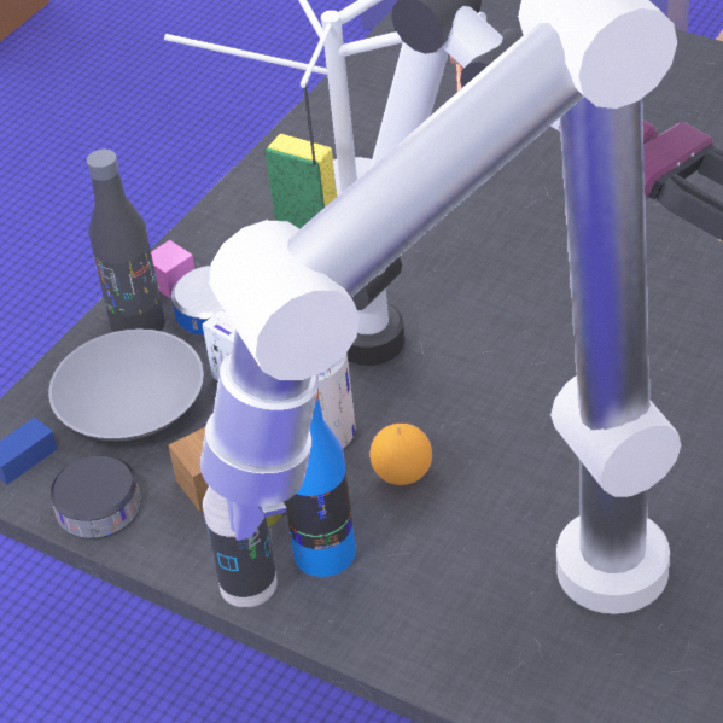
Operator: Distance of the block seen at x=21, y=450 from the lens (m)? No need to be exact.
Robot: 1.9m.
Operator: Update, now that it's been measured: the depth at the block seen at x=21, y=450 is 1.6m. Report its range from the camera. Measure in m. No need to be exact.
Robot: 1.6m.
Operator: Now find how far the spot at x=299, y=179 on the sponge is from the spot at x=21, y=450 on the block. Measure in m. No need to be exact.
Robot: 0.4m.
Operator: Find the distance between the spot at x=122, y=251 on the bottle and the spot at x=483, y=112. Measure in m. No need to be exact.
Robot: 0.6m.
